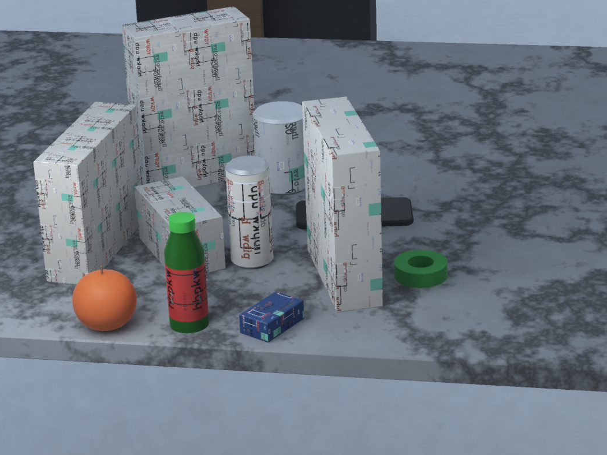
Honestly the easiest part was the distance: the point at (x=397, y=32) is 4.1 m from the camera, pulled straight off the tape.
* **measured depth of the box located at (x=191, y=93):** 1.76 m.
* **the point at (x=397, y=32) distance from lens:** 4.1 m.
